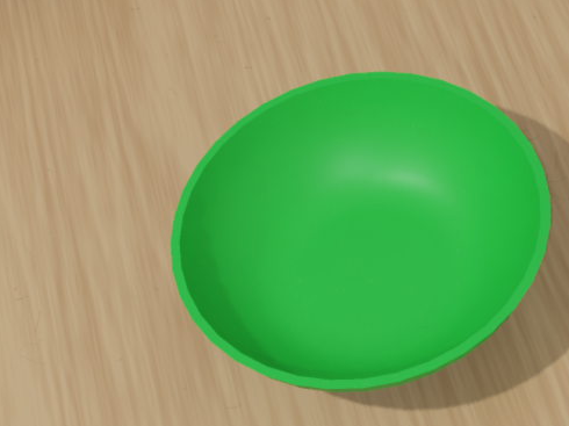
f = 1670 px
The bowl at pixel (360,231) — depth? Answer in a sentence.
The camera is 549 millimeters from the bowl at pixel (360,231).
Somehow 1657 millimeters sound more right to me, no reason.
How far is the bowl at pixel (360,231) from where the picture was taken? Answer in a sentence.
I'd say 549 millimeters.
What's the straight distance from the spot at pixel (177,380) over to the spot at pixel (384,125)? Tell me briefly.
Around 109 millimeters.
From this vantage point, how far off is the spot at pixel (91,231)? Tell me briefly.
Somewhere near 576 millimeters.
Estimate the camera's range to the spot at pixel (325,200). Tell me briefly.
About 558 millimeters from the camera.
